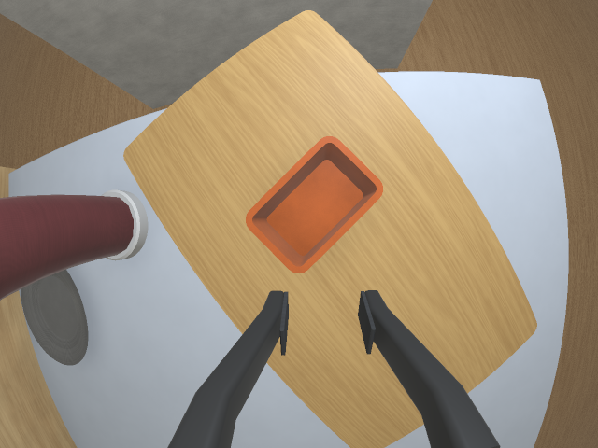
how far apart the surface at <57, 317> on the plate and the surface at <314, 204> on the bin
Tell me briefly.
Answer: Approximately 451 mm.
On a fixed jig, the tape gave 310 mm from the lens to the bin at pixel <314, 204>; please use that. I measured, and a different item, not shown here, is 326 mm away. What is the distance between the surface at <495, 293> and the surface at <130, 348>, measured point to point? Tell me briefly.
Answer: Straight line: 499 mm.
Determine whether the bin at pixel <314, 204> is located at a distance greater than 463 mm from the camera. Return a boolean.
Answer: False
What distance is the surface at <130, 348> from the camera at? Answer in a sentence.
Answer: The camera is 334 mm from the surface at <130, 348>.
